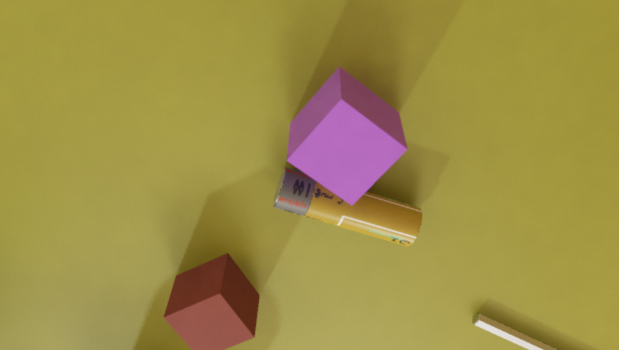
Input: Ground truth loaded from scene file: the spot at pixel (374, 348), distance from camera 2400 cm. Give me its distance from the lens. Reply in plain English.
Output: I think there's been a mix-up: it looks like 27.4 cm, not 2400 cm.
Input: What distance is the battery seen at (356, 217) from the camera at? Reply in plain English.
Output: Approximately 22.4 cm.
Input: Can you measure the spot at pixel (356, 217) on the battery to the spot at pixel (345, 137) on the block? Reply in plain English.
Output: Just about 3.8 cm.
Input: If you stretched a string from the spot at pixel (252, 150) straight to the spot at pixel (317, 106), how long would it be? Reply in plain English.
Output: About 3.3 cm apart.
